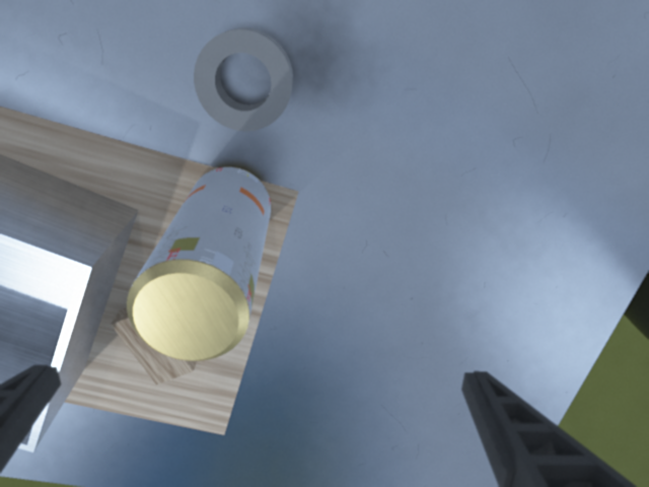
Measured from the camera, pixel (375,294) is 37 centimeters away.
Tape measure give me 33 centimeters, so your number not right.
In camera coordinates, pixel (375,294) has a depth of 33 centimeters.
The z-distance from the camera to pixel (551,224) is 31 centimeters.
